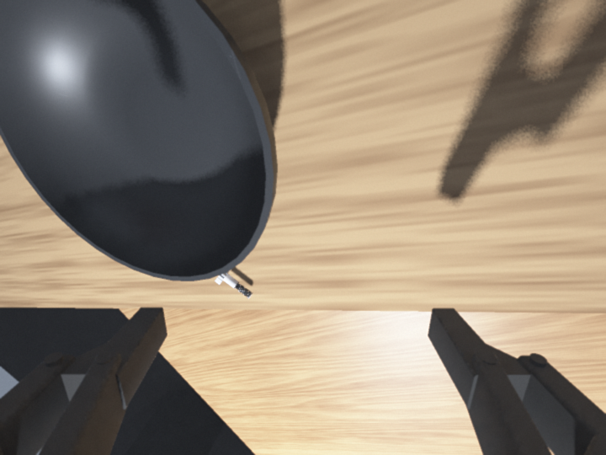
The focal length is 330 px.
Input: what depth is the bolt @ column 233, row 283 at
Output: 8.2 inches
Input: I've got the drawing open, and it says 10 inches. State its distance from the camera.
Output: 10 inches
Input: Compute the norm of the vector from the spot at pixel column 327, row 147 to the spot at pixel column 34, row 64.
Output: 6.6 inches
